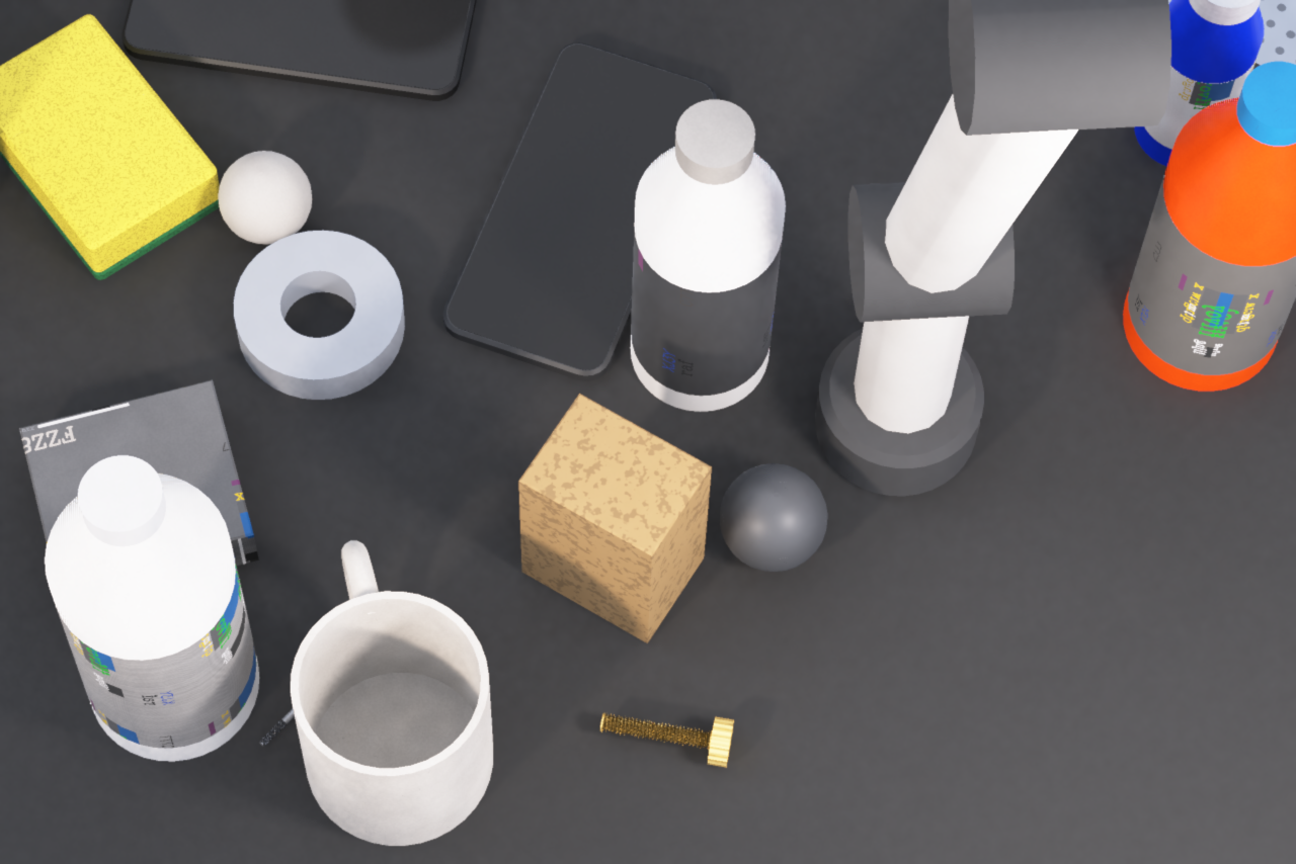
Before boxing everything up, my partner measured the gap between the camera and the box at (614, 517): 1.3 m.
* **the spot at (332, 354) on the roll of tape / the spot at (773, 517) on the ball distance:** 0.2 m
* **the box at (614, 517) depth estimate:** 1.3 m
